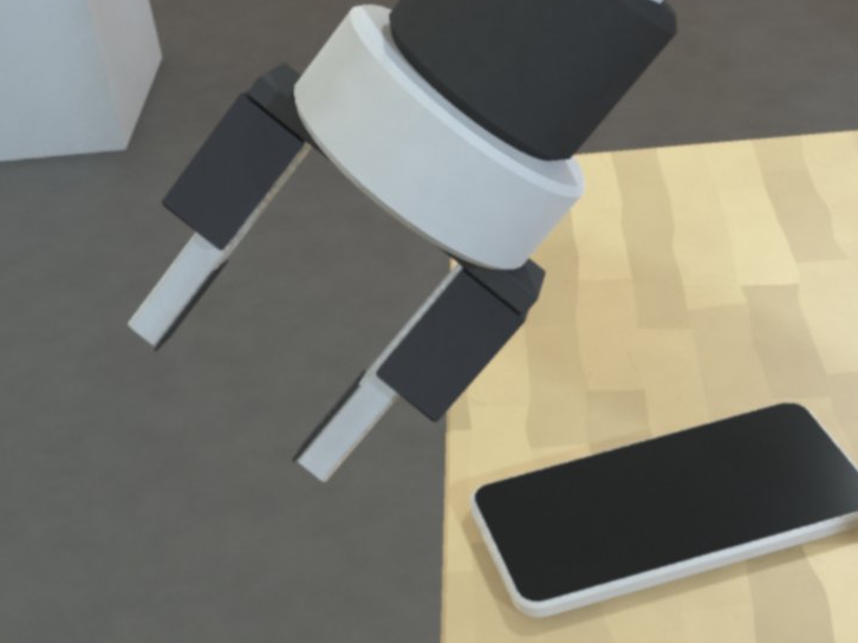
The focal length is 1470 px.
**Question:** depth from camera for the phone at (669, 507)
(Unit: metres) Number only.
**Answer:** 0.608

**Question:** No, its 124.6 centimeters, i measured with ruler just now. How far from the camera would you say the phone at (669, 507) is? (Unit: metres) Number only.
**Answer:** 1.246

